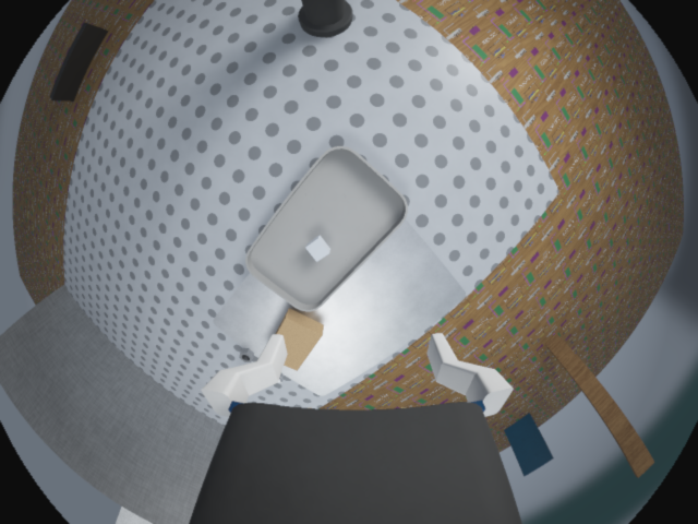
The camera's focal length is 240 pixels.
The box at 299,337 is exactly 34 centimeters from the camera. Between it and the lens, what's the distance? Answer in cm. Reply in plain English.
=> 34 cm from the camera.
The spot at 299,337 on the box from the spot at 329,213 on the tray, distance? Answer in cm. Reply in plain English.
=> I get 18.8 cm.
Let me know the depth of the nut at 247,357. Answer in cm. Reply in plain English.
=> The depth is 38.9 cm.
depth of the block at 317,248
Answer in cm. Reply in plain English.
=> That's 29.4 cm.
